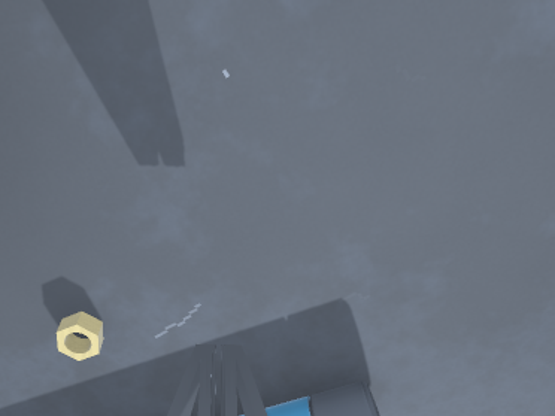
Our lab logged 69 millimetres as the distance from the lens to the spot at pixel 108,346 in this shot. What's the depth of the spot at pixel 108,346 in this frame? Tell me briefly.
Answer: It's 69 millimetres, as stated.
